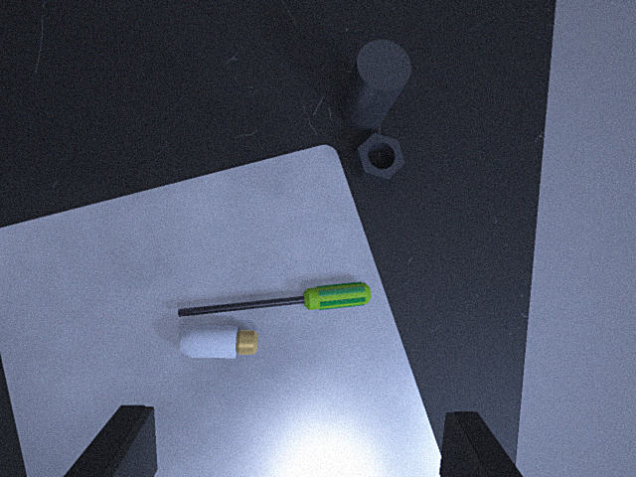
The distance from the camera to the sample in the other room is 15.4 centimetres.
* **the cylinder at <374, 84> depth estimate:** 27 centimetres
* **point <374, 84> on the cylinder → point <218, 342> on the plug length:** 19.3 centimetres
